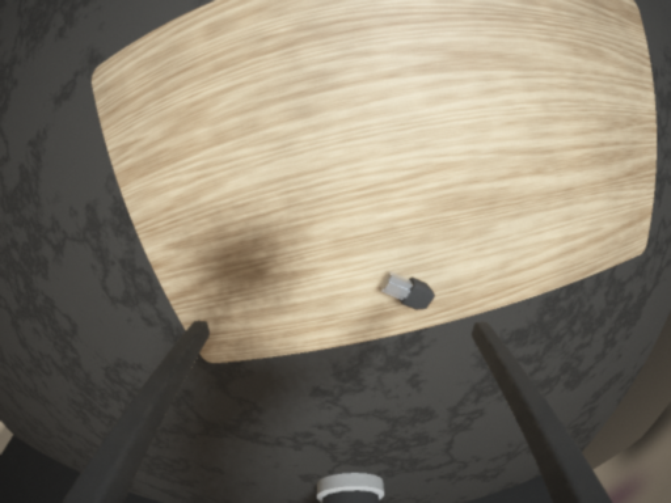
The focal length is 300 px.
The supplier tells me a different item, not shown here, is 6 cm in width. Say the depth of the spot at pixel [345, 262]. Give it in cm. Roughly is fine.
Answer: 18
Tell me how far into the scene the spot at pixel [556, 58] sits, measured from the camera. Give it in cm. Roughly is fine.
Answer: 12
